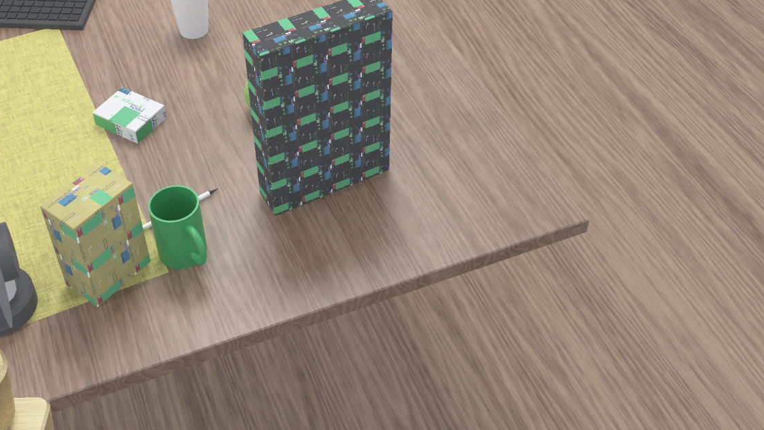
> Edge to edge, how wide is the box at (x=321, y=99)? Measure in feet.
roughly 0.7 ft
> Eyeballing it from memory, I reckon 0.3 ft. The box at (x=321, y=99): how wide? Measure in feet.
roughly 0.7 ft
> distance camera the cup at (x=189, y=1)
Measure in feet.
roughly 5.6 ft
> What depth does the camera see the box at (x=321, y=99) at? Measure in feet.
roughly 4.5 ft
